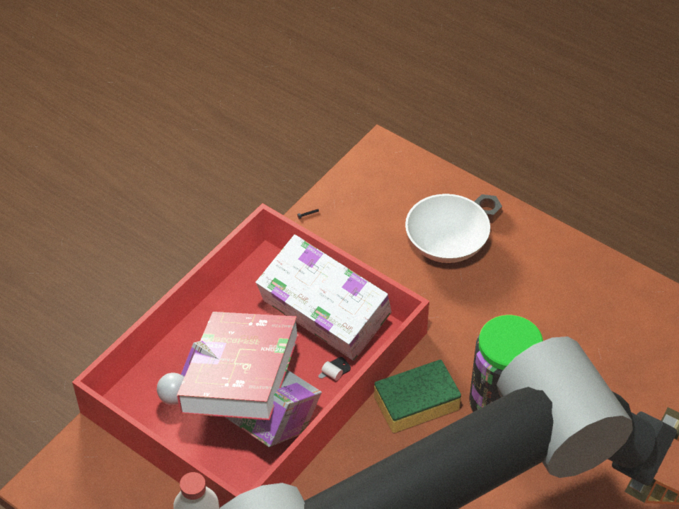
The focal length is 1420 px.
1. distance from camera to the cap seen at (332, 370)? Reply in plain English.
I'd say 1.97 m.
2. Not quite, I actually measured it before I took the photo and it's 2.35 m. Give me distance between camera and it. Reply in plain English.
It's 2.35 m, as stated.
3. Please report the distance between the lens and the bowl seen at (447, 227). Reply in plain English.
The camera is 2.57 m from the bowl seen at (447, 227).
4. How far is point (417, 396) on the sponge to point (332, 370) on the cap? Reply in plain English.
0.15 m
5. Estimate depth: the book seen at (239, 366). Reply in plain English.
That's 2.22 m.
